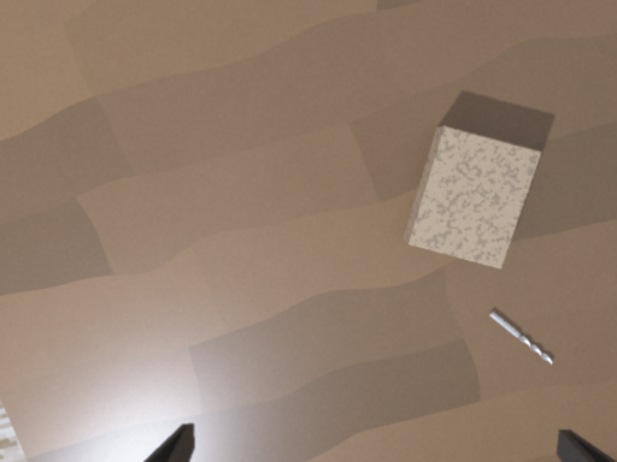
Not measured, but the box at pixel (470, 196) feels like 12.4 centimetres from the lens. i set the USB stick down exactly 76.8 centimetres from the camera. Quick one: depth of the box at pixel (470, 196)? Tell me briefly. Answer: It's roughly 28.8 centimetres from the lens.
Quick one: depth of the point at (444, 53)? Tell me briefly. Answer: The point at (444, 53) sits about 29.7 centimetres away.
